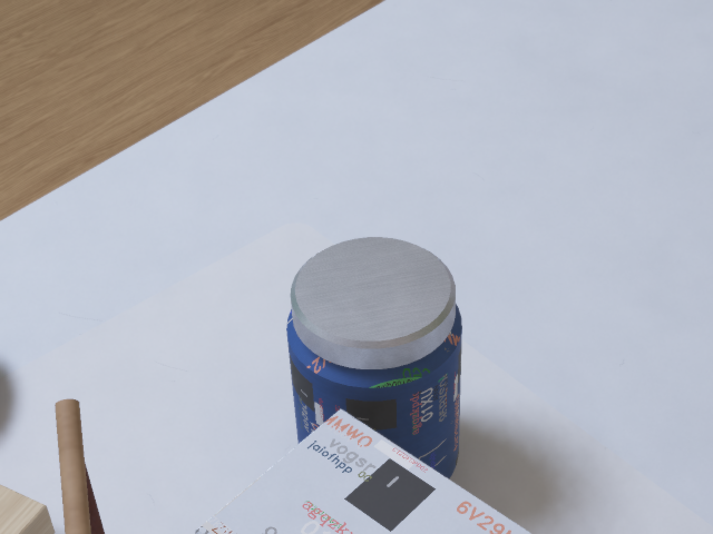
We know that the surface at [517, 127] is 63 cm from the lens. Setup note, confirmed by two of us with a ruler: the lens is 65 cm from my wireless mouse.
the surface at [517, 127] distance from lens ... 63 cm
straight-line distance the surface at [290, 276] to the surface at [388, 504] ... 19.4 cm
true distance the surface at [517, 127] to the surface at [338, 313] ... 25.8 cm
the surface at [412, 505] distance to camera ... 37.1 cm
